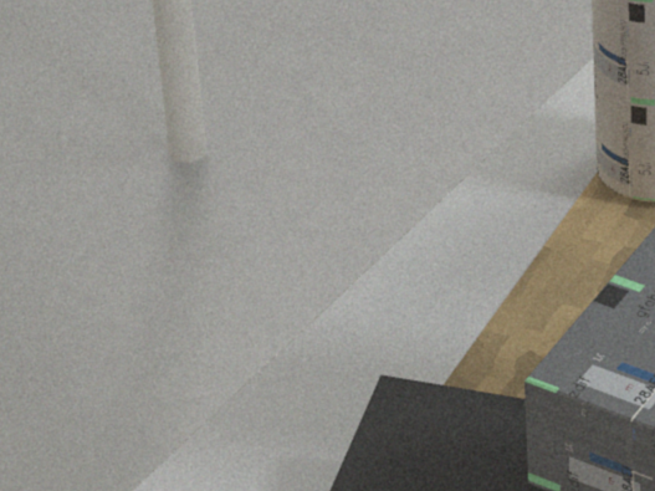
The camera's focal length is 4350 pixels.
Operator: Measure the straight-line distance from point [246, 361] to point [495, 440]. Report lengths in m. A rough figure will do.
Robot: 1.3
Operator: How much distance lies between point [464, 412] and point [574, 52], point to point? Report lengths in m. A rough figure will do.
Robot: 1.5
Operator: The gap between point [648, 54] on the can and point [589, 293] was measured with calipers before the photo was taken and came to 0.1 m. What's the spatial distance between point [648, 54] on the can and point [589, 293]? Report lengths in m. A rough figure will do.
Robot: 0.1
